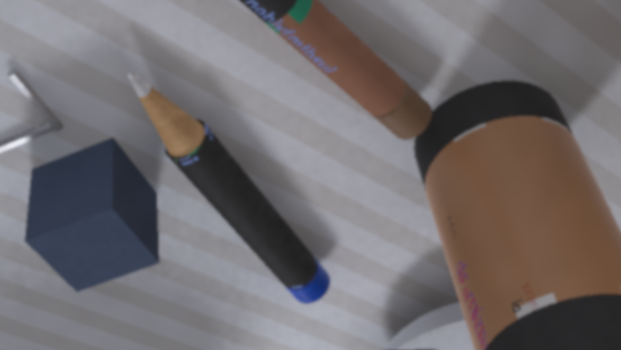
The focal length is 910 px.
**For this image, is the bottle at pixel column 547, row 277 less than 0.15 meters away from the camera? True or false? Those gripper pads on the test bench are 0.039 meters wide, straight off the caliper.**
False

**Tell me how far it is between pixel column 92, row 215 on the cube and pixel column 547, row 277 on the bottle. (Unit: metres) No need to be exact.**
0.12

